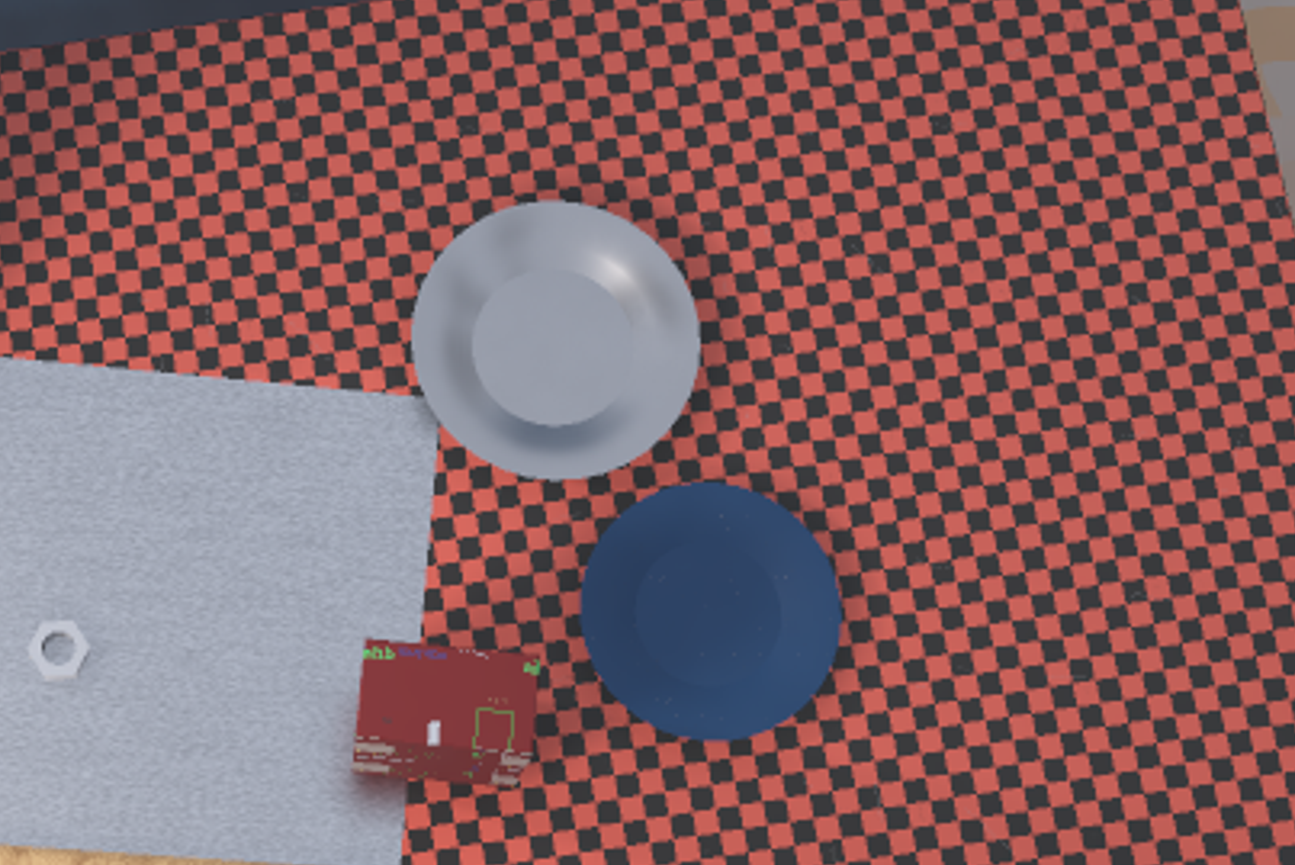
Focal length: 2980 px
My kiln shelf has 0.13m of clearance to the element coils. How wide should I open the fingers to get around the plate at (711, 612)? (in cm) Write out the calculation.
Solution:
Distance ~ 177.1 cm
Opposite edges: (618, 519), (802, 703)
Size in the image = sqrt((802 - 618)**2 + (703 - 519)**2) = 260 px
Real size = distance * size in the image / focal length = 177.1 * 260 / 2980 = 15.5 cm
